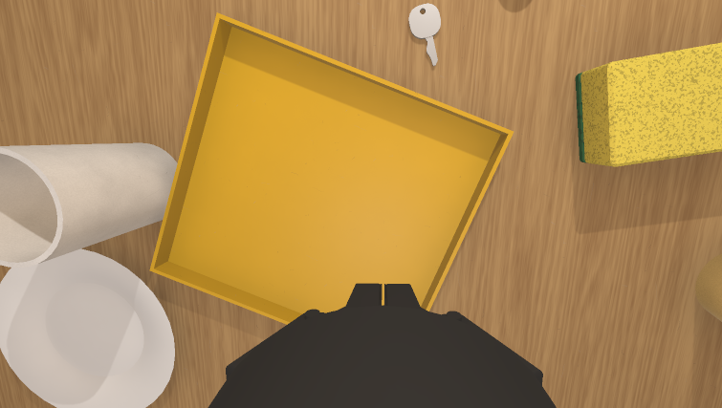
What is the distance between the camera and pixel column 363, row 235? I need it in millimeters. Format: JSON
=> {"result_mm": 255}
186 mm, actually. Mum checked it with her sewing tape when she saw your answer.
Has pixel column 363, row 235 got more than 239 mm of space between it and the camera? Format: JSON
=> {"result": false}
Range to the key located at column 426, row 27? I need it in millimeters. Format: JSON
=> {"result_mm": 159}
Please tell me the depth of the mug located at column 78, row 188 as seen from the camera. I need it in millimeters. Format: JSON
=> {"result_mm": 133}
